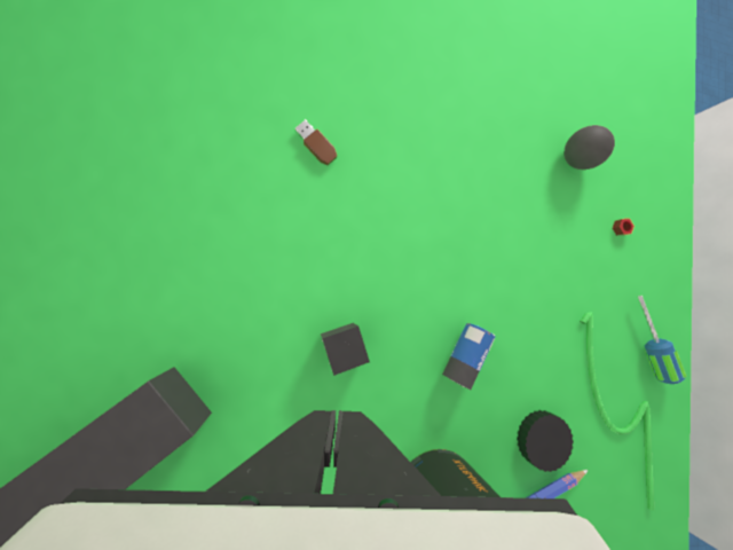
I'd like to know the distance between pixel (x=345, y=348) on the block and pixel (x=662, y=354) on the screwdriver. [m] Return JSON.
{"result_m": 0.311}

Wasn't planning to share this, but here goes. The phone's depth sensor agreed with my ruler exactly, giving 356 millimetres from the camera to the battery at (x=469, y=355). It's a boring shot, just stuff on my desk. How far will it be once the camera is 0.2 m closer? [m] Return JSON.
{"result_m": 0.156}

